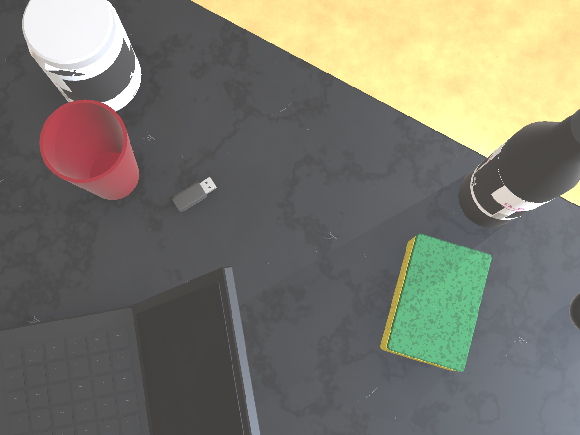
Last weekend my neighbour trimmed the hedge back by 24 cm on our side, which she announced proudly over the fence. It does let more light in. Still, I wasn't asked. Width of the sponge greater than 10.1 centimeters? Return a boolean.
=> false
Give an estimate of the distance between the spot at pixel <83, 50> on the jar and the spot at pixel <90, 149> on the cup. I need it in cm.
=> As the crow flies, the spot at pixel <83, 50> on the jar to the spot at pixel <90, 149> on the cup is 10.9 centimeters.
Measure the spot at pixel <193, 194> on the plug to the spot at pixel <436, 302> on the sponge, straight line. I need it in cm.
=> The 3D distance between the spot at pixel <193, 194> on the plug and the spot at pixel <436, 302> on the sponge comes to 24.4 centimeters.
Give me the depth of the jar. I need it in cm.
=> Along the camera's viewing axis, the jar is 54.9 centimeters out.
